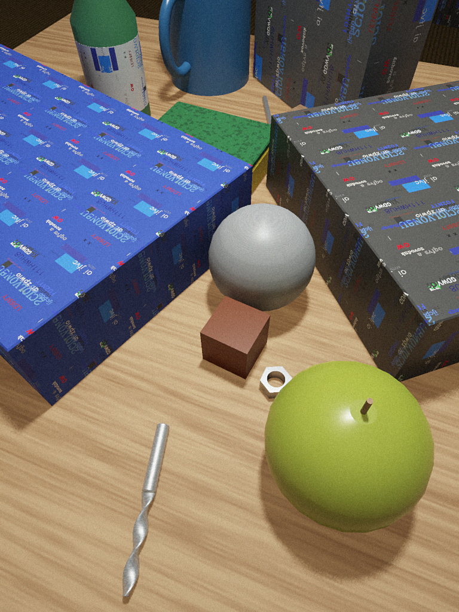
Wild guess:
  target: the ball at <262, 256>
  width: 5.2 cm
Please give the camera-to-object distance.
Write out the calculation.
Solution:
Real size ≈ 6.3 cm
Opposite edges: (213, 235), (312, 275)
Size in pixels = sqrt((312 - 213)^2 + (275 - 235)^2) = 107 px
Focal length ≈ 420 px
Depth = focal length * real size / size in pixels = 420 * 6.3 / 107 = 24.7 cm
